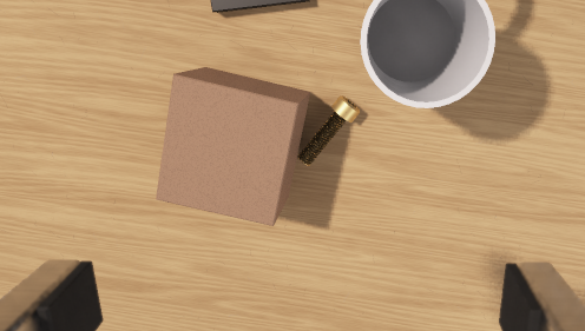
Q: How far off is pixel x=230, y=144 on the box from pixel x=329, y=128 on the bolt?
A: Roughly 77 millimeters
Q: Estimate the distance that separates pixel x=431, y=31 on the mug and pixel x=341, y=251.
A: Roughly 179 millimeters
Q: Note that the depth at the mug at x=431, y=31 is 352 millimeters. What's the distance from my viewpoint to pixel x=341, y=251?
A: Roughly 407 millimeters
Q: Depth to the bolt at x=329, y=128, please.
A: Roughly 370 millimeters
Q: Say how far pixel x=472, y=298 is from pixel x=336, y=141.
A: Roughly 166 millimeters
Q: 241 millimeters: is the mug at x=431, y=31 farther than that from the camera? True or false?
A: True
